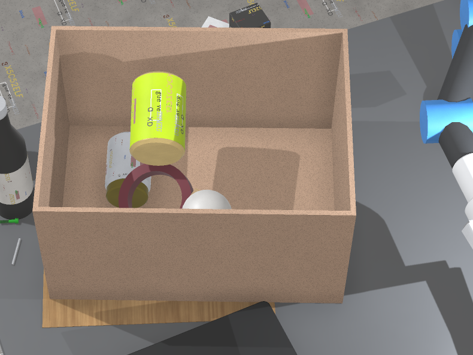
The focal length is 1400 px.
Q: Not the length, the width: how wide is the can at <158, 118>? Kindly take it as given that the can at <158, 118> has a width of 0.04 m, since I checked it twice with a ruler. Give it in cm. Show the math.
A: True size = 4.0 cm (your figure)
No estimate is needed, so the answer is 4.0 cm.
